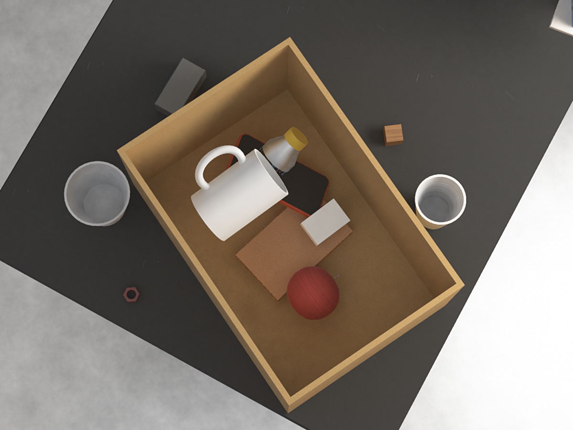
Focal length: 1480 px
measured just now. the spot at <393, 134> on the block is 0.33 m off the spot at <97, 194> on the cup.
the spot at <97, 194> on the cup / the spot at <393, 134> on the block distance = 0.33 m
